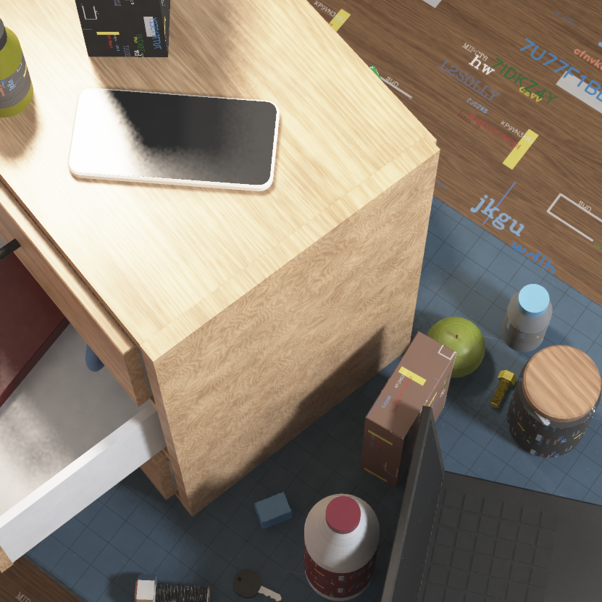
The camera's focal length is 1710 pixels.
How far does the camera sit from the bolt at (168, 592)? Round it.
In camera coordinates, the bolt at (168, 592) has a depth of 5 feet.
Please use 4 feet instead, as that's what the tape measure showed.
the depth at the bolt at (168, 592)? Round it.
Relative to the camera, the bolt at (168, 592) sits at a depth of 4 feet.
